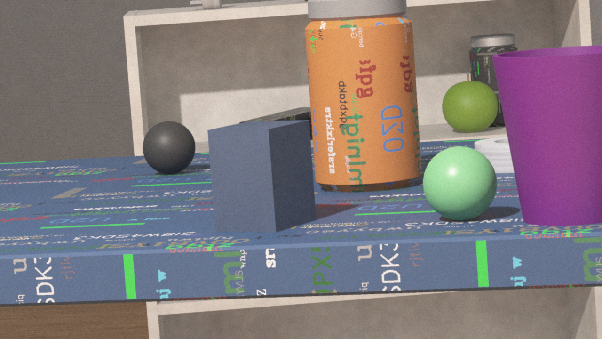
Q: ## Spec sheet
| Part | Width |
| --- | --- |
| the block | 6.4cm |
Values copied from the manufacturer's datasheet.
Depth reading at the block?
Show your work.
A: Real size ≈ 6.4 cm (your figure)
Endpoints: (211, 180), (312, 173)
Size in the image = √((312 - 211)² + (180 - 173)²) = 101 px
Focal length ≈ 2050 px
Depth = focal length · real size / size in the image = 2050 · 6.4 / 101 = 129.9 cm
